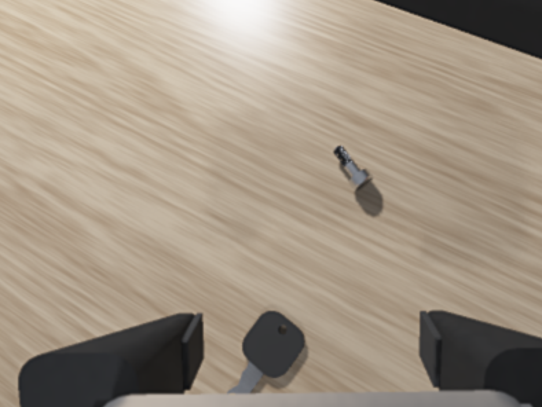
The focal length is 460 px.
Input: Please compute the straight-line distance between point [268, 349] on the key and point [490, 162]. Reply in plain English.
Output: They're about 13.2 cm apart.
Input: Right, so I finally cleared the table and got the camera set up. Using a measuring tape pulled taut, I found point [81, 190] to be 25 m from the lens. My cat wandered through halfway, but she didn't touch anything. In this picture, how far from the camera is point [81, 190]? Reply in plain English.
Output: That 25 m doesn't fit this picture. I'd estimate 25 cm.
